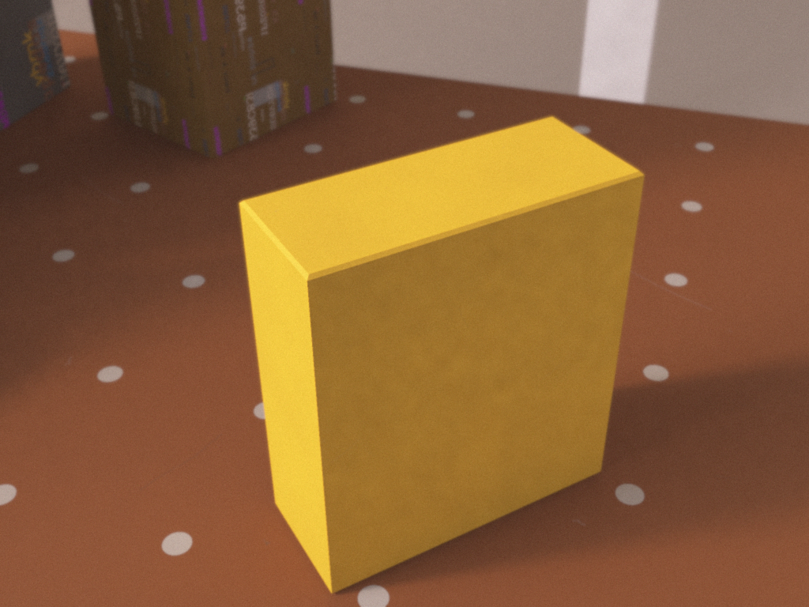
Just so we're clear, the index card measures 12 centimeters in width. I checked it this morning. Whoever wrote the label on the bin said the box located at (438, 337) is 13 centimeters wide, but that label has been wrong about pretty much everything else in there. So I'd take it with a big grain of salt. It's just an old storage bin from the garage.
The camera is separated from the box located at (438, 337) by 21.4 centimeters.
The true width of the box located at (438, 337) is 9 centimeters.
